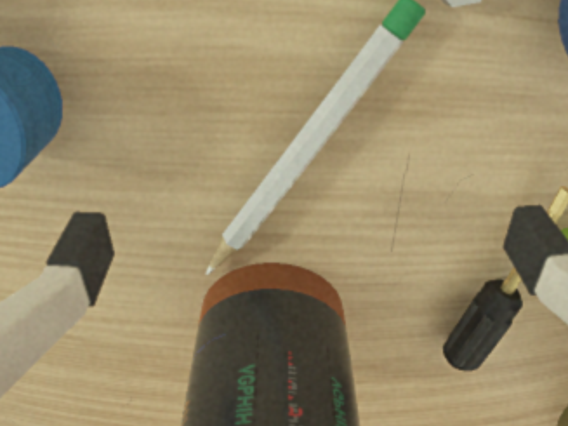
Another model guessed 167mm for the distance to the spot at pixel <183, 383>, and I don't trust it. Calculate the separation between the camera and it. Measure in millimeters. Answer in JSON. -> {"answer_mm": 226}
